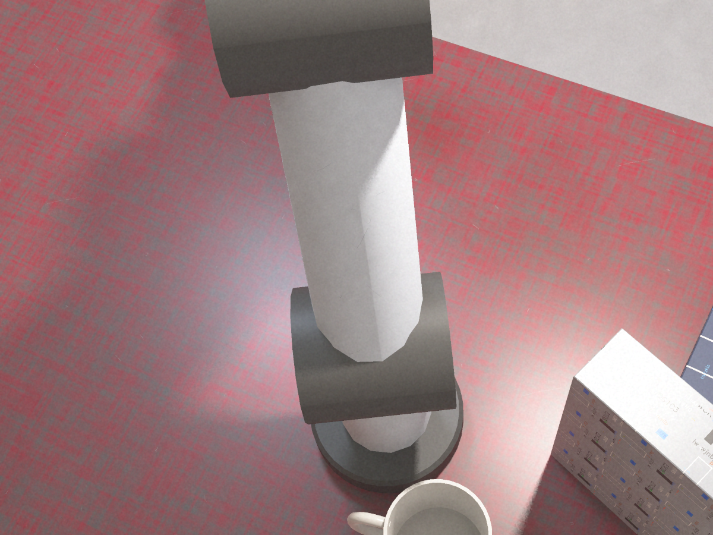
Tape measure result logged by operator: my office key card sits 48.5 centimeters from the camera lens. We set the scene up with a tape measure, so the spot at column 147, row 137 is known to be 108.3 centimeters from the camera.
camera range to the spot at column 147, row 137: 108.3 centimeters
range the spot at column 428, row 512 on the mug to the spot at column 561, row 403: 15.1 centimeters
